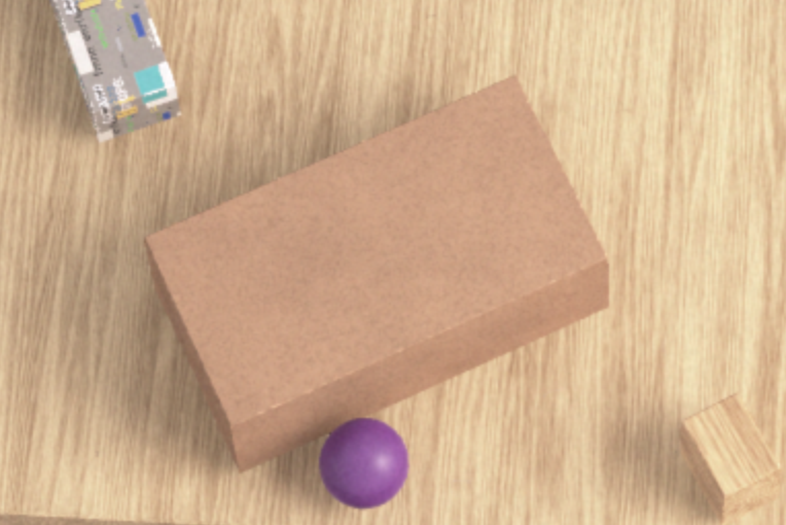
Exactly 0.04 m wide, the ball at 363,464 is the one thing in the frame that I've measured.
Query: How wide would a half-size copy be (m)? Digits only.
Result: 0.02
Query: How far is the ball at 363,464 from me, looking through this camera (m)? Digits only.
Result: 2.17
